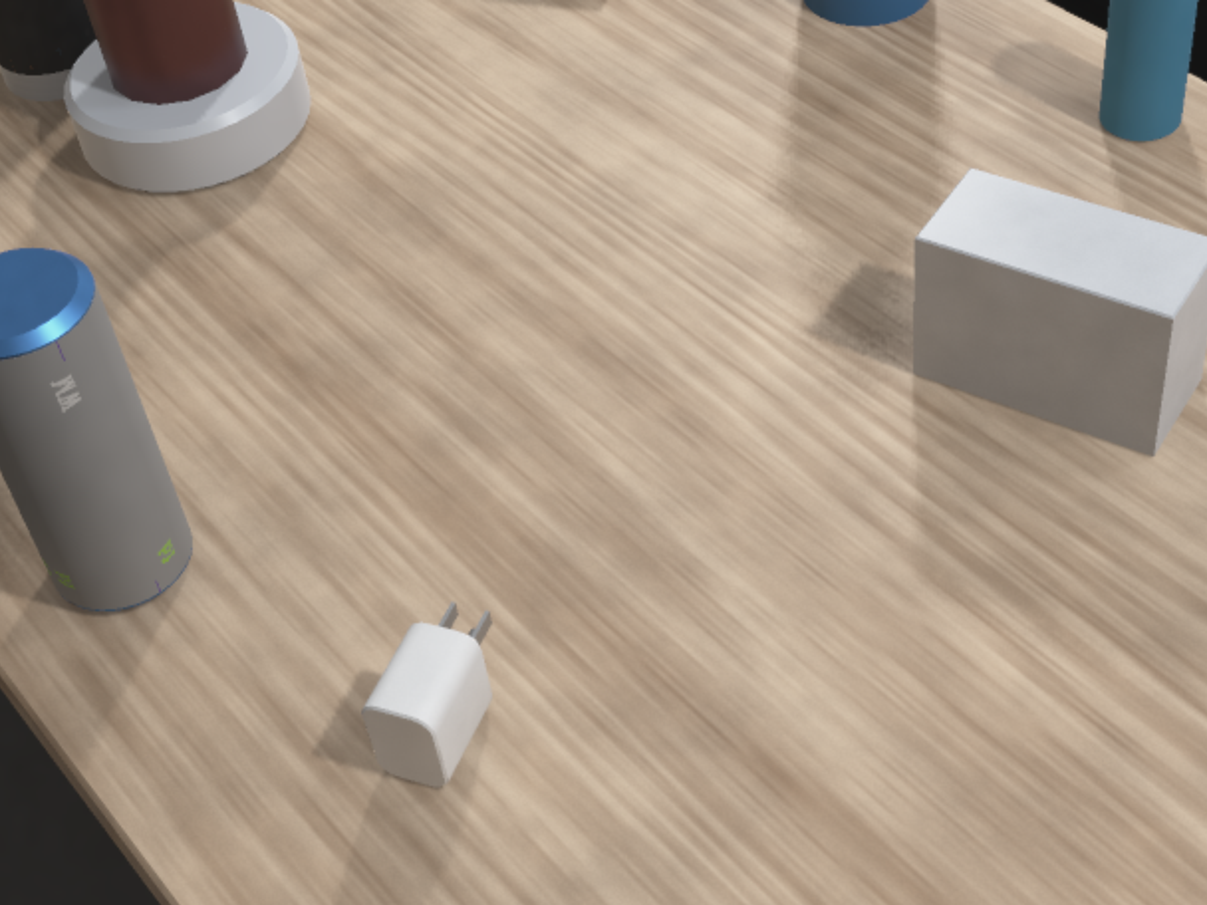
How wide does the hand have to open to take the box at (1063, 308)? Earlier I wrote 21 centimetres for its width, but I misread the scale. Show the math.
Depth ≈ 70.8 cm
Edge pixels: (915, 269), (1204, 353)
Size in pixels = sqrt((1204 - 915)^2 + (353 - 269)^2) = 301 px
Focal length ≈ 1960 px
Actual size = depth * size in pixels / focal length = 70.8 * 301 / 1960 = 10.9 cm
